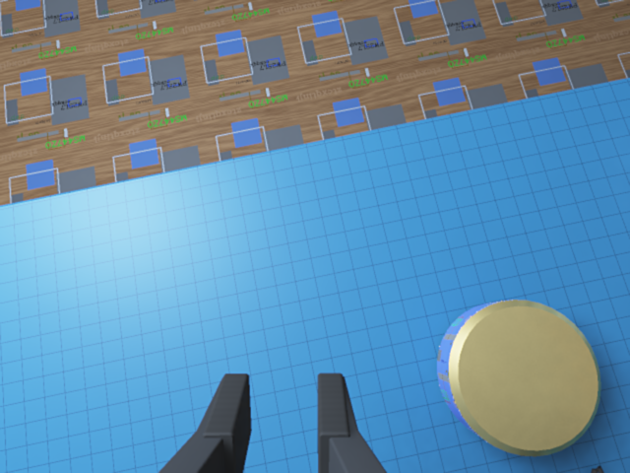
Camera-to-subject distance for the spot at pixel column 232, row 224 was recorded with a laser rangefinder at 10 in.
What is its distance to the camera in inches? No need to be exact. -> 10
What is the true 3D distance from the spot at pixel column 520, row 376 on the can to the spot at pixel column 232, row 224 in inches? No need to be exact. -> 7
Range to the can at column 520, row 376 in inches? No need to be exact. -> 8
